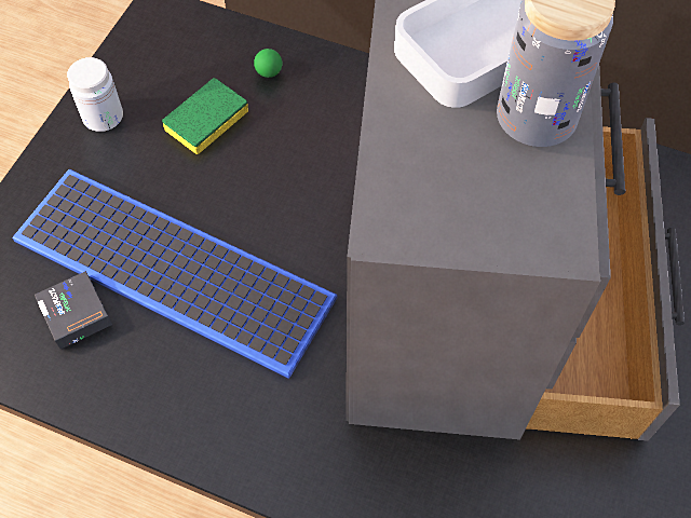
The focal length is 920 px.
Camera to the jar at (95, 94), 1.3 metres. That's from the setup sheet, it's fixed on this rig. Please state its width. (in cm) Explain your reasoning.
Depth = 130.0 cm, as given
Edges: (75, 100), (115, 87)
Size in the image = sqrt((115 - 75)**2 + (100 - 87)**2) = 42 px
Real size = depth * size in the image / focal length = 130.0 * 42 / 920 = 5.9 cm
